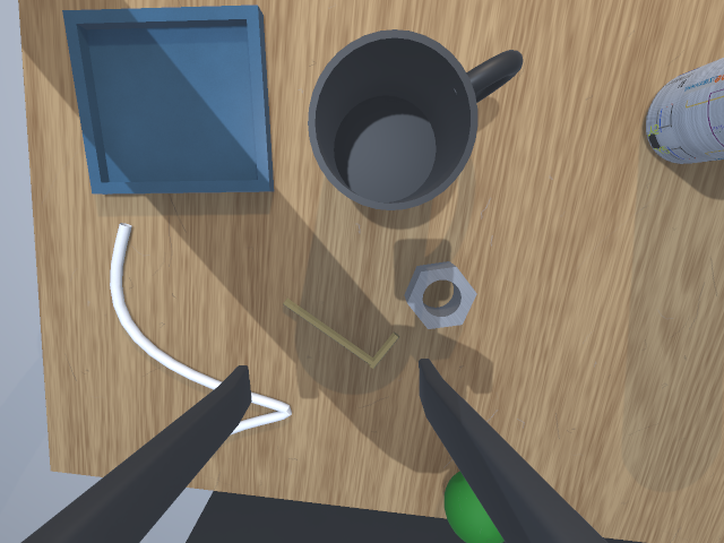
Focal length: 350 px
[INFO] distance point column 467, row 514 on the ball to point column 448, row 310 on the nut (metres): 0.134
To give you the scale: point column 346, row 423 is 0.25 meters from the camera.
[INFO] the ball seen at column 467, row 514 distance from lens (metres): 0.217
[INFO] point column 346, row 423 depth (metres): 0.25
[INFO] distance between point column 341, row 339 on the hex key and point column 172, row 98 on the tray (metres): 0.179
